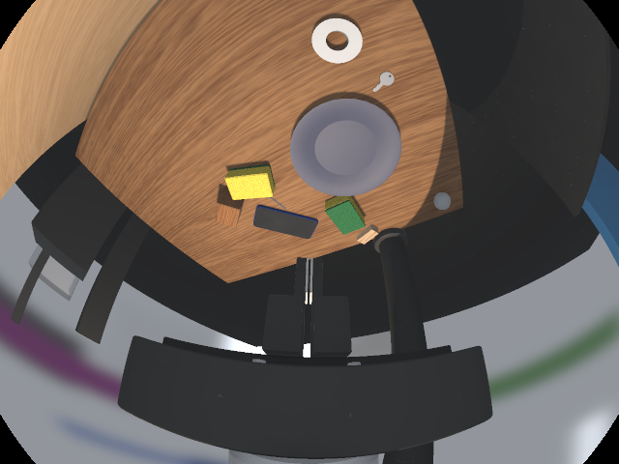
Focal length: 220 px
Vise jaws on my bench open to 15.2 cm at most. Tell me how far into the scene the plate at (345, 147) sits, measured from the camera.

Approximately 37.9 cm.

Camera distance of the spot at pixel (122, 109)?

Estimated at 29.5 cm.

